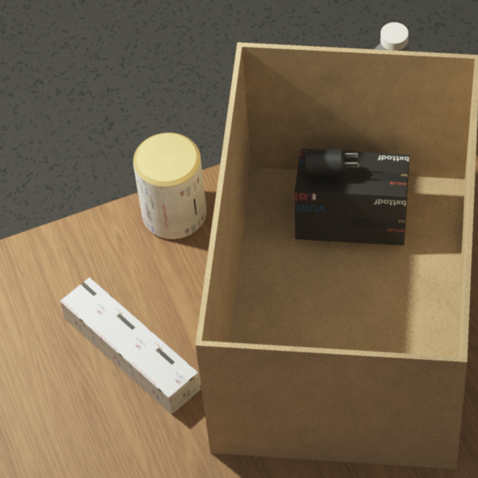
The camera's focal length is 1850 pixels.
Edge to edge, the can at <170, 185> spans 0.07 m.
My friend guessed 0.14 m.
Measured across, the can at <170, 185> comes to 0.07 m.
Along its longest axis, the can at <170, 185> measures 0.13 m.
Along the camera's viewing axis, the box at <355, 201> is 2.04 m out.
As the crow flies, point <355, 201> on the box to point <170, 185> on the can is 0.2 m.
